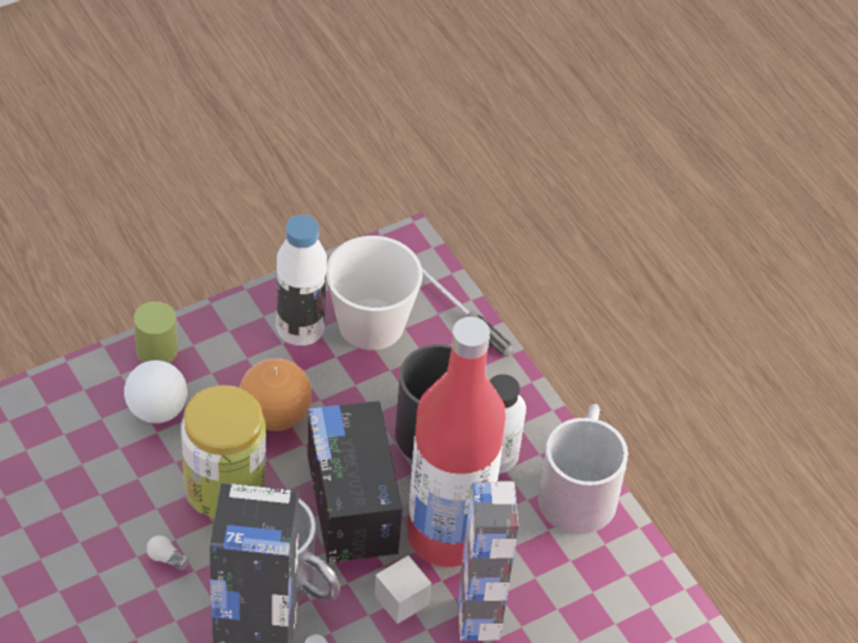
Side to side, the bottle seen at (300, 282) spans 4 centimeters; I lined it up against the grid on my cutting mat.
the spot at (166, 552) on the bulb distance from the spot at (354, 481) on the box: 16 centimeters
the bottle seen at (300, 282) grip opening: 4 centimeters
